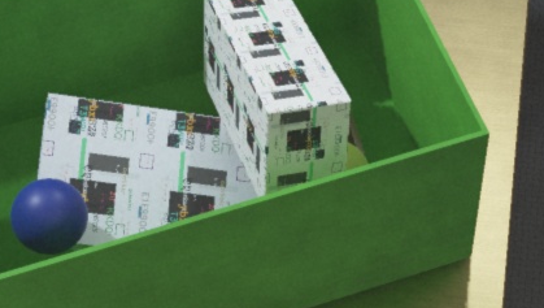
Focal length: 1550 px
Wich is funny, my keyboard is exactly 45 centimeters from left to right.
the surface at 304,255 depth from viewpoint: 116.7 centimeters.
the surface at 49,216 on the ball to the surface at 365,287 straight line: 26.4 centimeters.
